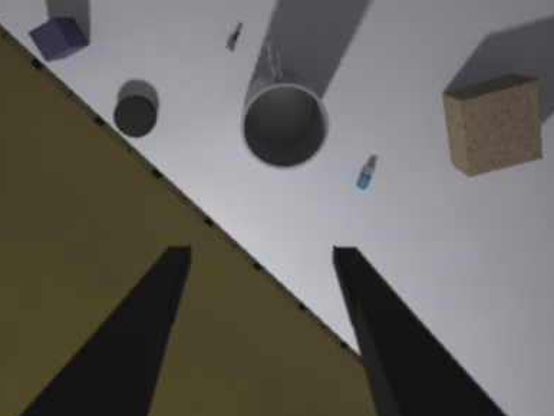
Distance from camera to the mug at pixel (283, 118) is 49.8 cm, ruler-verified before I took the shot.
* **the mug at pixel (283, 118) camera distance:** 49.8 cm
